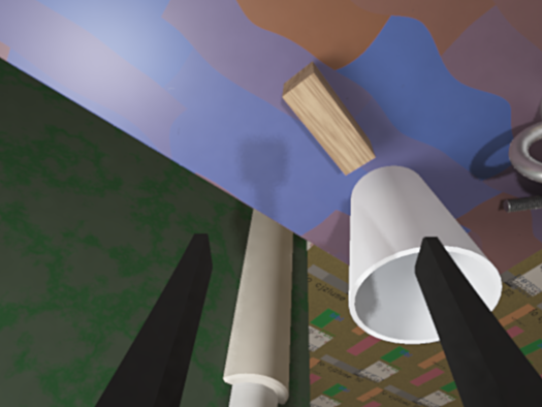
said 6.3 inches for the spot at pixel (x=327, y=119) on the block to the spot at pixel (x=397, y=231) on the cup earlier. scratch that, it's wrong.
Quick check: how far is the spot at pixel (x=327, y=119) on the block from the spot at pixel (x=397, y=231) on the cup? Approximately 3.1 inches
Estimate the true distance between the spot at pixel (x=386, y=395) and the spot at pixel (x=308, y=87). Approximately 74.2 inches
